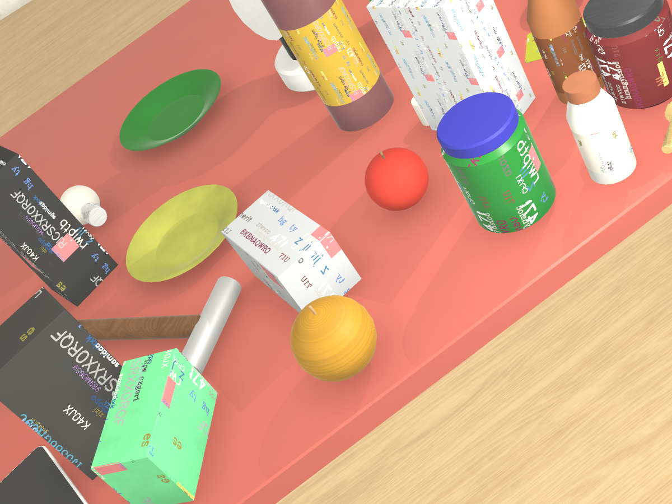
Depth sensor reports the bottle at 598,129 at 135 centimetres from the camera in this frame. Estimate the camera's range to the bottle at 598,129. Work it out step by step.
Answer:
Distance from the camera ~ 135.0 cm (your figure)
Answer: 135.0 cm
